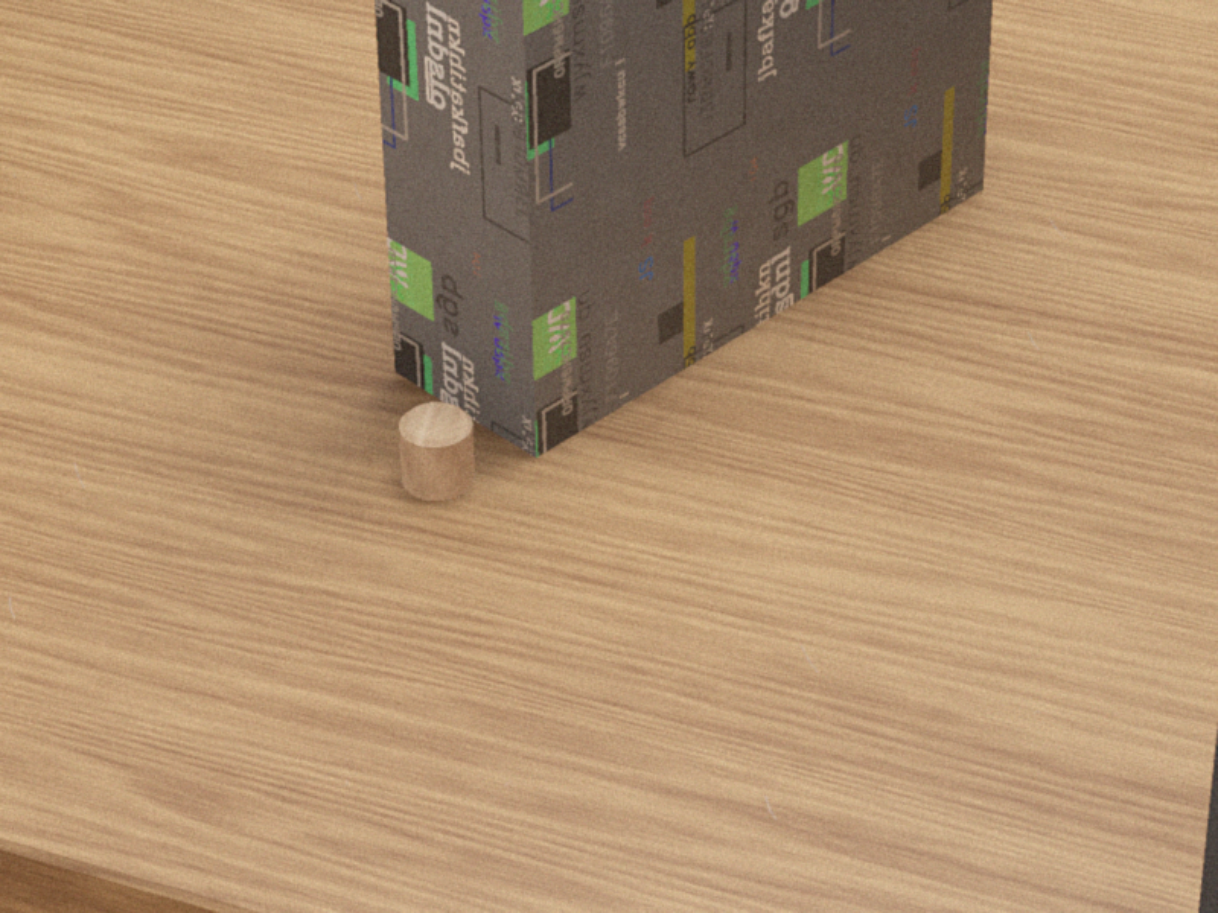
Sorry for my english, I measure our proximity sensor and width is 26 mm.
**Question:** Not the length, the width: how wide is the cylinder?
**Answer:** 20 mm

